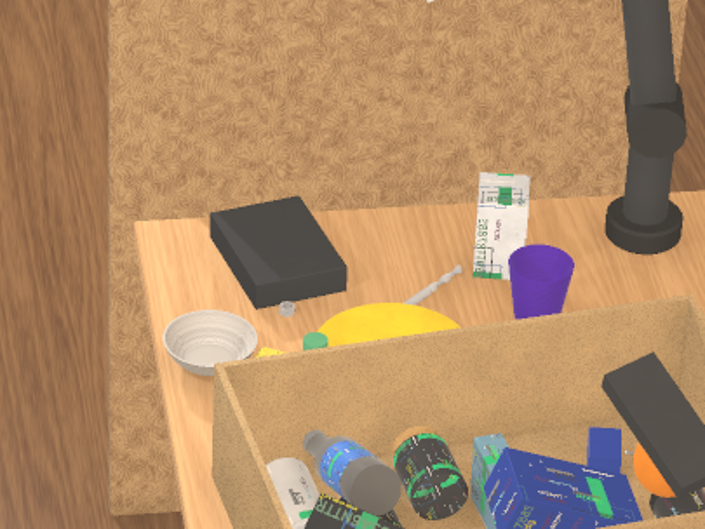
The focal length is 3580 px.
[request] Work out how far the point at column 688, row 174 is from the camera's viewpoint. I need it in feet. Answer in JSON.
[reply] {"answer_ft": 20}
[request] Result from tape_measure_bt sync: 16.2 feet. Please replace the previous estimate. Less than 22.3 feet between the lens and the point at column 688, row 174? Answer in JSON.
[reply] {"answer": true}
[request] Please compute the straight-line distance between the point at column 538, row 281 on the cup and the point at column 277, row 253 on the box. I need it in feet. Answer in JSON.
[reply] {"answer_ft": 0.9}
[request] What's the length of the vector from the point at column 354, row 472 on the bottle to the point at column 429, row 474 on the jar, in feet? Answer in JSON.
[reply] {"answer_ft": 0.5}
